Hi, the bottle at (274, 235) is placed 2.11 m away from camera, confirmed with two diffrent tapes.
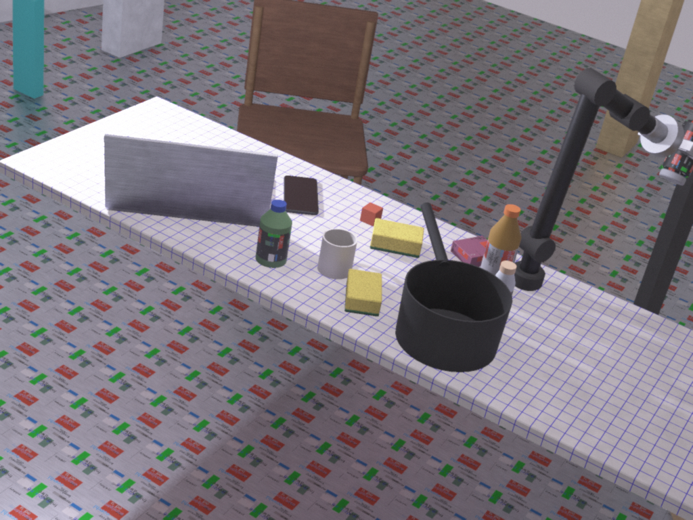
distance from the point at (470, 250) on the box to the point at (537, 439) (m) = 0.53
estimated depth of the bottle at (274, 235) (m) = 2.11
